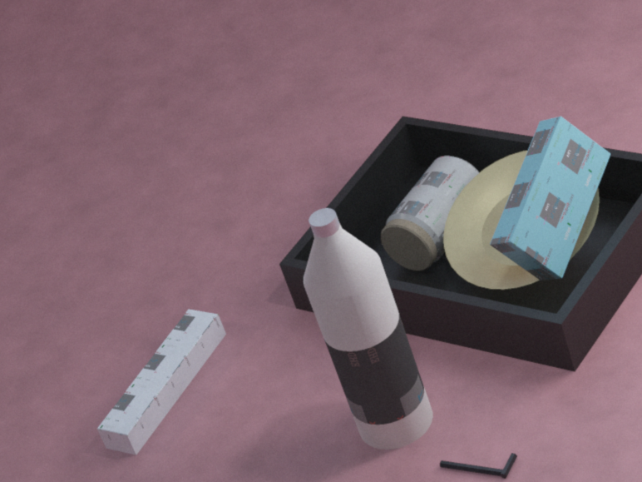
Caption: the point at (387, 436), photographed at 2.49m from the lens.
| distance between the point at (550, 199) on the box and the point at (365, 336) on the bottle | 0.31m |
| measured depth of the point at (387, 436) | 2.49m |
